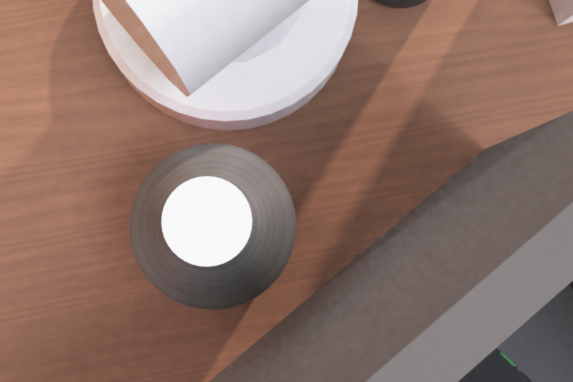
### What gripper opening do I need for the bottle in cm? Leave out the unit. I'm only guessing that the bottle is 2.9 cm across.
6.4

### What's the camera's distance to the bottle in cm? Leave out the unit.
24.1

